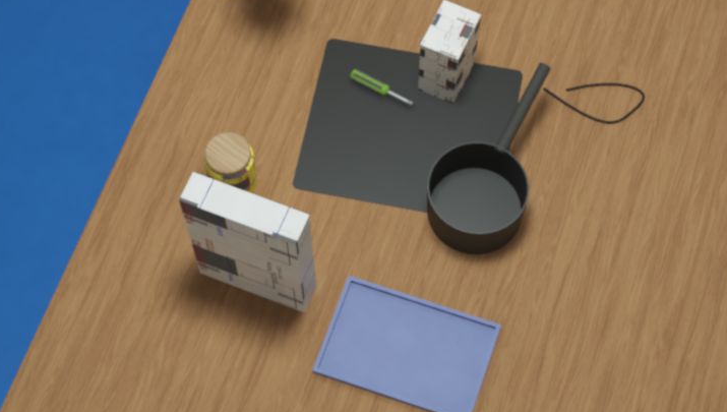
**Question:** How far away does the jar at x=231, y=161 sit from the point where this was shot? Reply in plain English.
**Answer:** The depth of the jar at x=231, y=161 is 2.5 m.

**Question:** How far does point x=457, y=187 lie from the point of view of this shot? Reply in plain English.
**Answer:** In camera coordinates, point x=457, y=187 has a depth of 2.6 m.

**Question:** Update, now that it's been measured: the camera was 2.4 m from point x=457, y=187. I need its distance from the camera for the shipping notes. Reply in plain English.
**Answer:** Along the camera's viewing axis, point x=457, y=187 is 2.4 m out.

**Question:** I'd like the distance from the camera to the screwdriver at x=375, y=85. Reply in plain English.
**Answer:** The camera sees the screwdriver at x=375, y=85 at a depth of 2.5 m.

